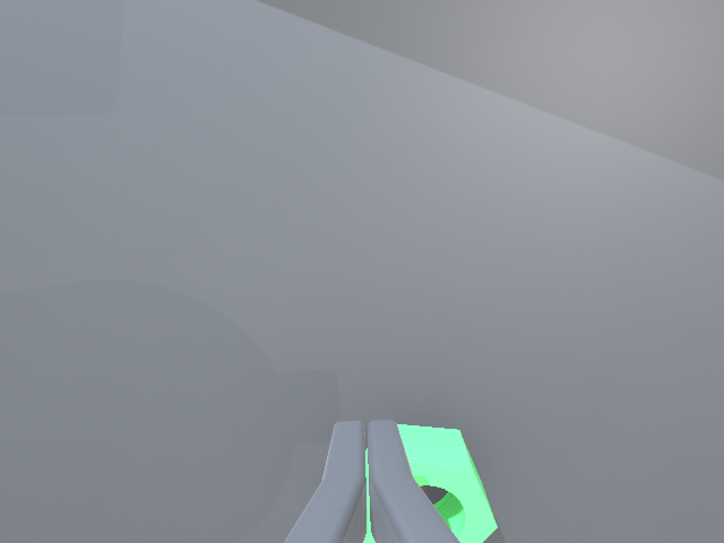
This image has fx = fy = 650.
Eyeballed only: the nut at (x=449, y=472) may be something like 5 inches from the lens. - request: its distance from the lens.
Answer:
Depth: 6 inches.
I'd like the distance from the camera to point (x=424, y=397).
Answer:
Around 7 inches.
